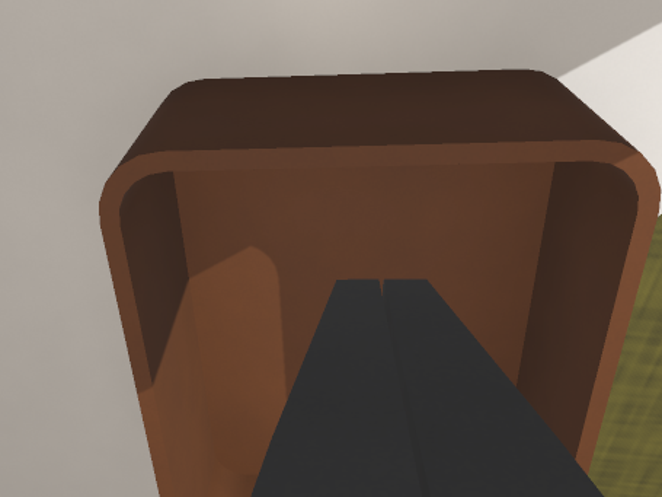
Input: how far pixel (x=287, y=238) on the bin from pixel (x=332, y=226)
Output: 15 mm.
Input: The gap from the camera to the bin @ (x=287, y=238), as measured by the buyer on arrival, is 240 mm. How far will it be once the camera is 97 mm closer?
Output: 143 mm.
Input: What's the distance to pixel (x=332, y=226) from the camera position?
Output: 238 mm.
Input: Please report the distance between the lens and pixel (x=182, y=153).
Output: 159 mm.
